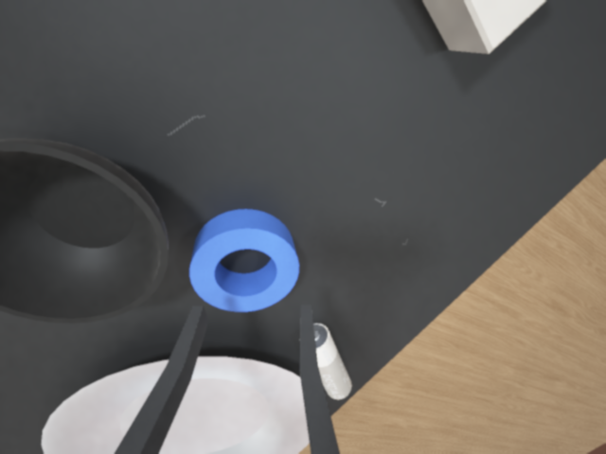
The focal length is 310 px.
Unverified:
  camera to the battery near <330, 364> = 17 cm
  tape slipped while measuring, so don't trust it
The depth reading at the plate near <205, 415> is 25 cm.
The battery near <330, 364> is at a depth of 22 cm.
